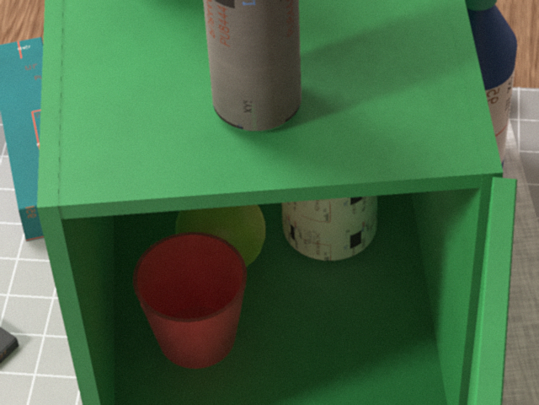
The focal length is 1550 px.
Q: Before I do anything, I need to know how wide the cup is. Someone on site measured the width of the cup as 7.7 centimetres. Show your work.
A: True size ≈ 7.7 cm, as given
There's nothing to calculate: the width is 7.7 cm.
